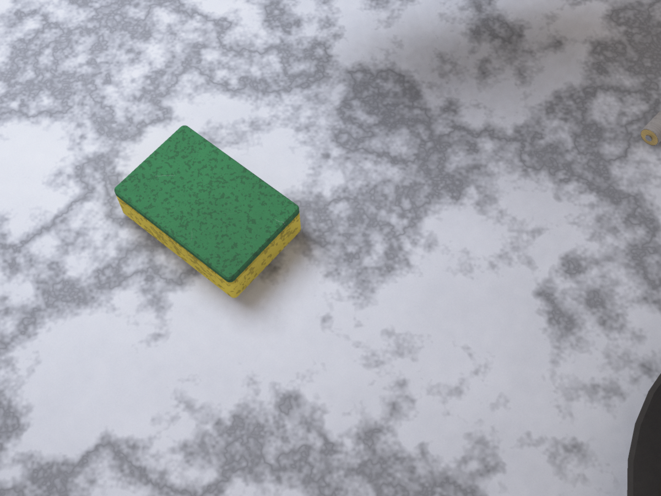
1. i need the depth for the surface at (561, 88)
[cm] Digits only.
67.3
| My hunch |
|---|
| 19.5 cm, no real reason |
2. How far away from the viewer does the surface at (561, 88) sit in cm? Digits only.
67.3
